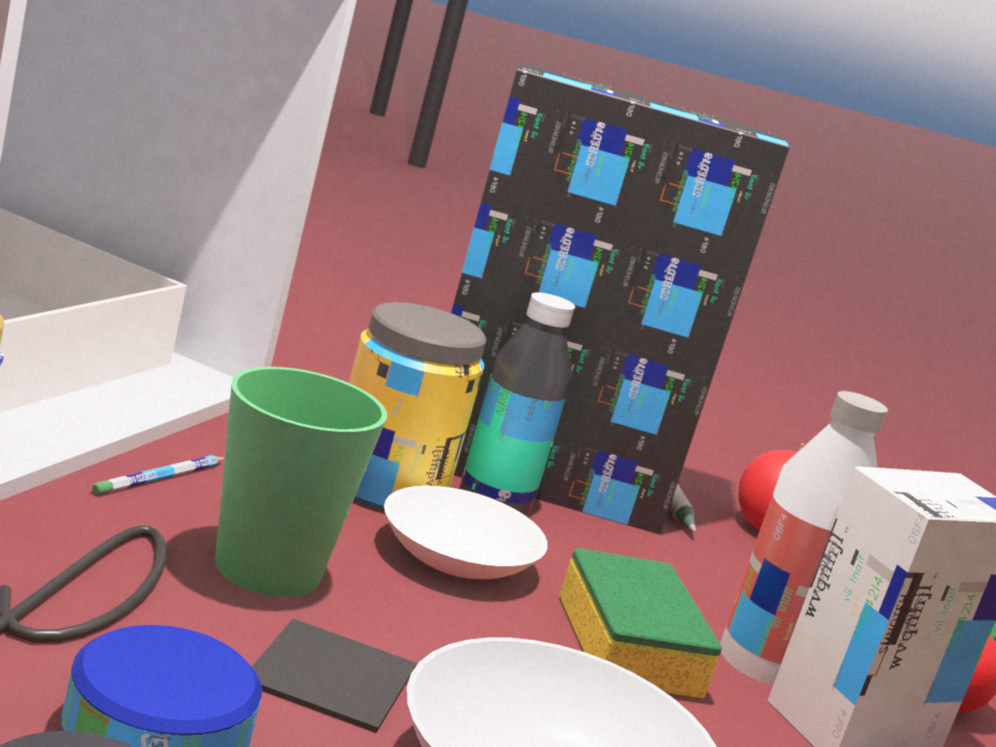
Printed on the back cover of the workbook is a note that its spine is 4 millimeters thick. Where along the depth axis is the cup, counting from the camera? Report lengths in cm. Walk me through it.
Real span: about 13.0 cm
Opposite edges: (291, 596), (311, 372)
Span in the image = sqrt((311 - 291)^2 + (596 - 372)^2) = 225 px
Focal length: about 1450 px
Distance = focal length * real span / span in the image = 1450 * 13.0 / 225 = 83.8 cm
